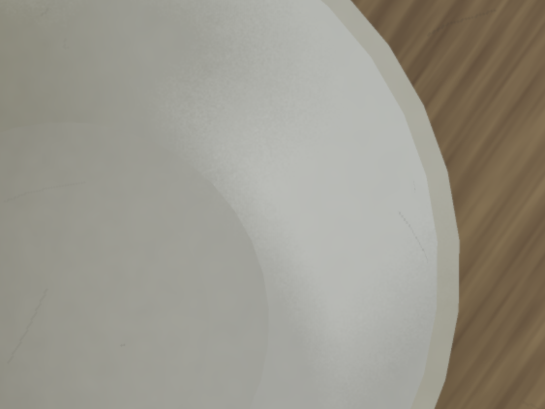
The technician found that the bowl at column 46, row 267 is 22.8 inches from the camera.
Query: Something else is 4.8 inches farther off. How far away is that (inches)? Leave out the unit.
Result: 27.6
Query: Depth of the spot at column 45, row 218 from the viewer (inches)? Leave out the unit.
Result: 22.9
